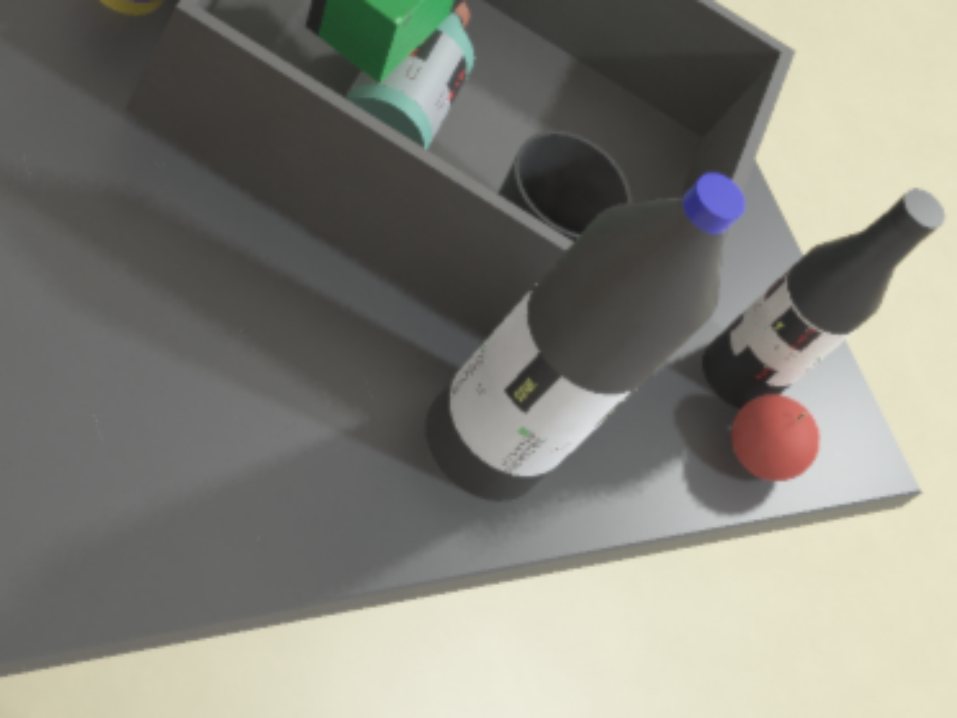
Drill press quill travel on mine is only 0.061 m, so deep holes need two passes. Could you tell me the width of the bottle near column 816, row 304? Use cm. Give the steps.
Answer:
Depth ≈ 131.2 cm
Edge pixels: (795, 263), (856, 329)
Size in the image = √((856 - 795)² + (329 - 263)²) = 90 px
Focal length ≈ 1940 px
Physical size = depth × size in the image / focal length = 131.2 × 90 / 1940 = 6.1 cm
